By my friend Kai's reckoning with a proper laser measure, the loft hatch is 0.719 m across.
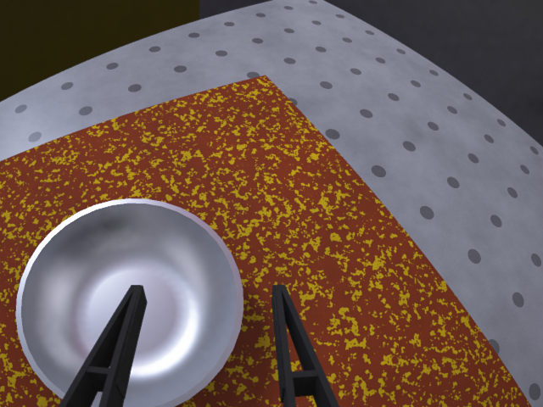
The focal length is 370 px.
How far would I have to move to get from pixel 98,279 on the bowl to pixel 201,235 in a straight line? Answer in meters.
0.061 m
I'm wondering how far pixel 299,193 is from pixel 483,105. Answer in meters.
0.254 m or so.
